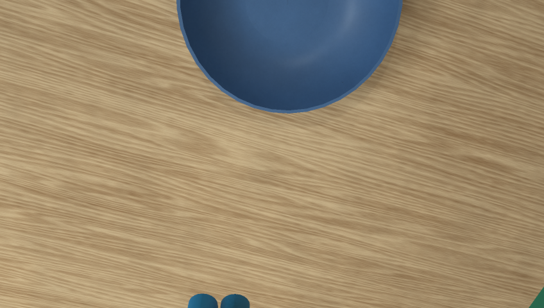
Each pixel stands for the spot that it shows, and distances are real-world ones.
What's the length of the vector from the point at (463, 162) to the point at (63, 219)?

Around 44.6 cm.

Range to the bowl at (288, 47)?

Around 42.1 cm.

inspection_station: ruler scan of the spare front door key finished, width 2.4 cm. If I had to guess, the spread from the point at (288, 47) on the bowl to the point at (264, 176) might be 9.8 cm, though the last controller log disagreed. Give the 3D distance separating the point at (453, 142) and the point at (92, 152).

Around 38 cm.

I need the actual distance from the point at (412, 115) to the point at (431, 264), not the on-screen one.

Around 19.8 cm.

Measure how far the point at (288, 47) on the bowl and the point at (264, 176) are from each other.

Around 14.2 cm.

